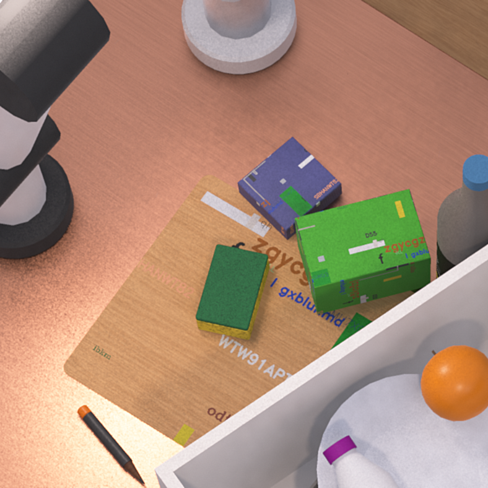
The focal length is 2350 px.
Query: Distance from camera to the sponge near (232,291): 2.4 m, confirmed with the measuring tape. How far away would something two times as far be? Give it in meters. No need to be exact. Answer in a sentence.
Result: Going by the figure you gave, it's 4.8 m.
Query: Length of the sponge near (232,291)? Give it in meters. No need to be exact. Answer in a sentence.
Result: Along its longest axis, the sponge near (232,291) measures 0.1 m.
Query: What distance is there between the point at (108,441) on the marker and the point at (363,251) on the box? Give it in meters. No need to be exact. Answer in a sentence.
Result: Taking depth into account, the point at (108,441) on the marker and the point at (363,251) on the box are 0.3 m apart.
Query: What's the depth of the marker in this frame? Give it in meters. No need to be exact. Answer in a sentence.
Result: Along the camera's viewing axis, the marker is 2.4 m out.
